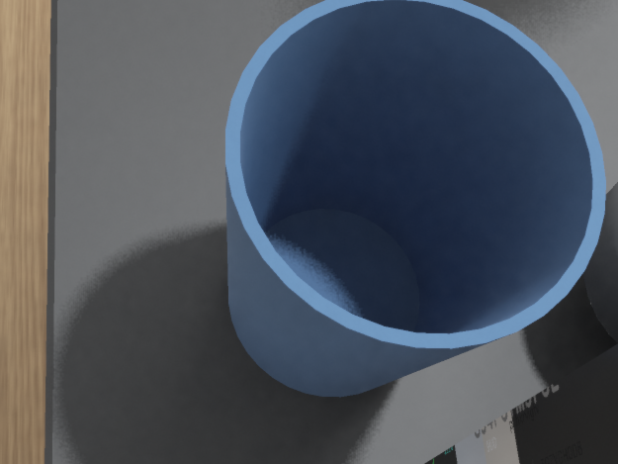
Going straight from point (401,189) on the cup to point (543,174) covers 5.8 centimeters.
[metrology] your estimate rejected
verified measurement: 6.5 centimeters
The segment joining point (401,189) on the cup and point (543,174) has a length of 6.5 centimeters.
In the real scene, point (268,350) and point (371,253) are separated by 6.2 centimeters, point to point.
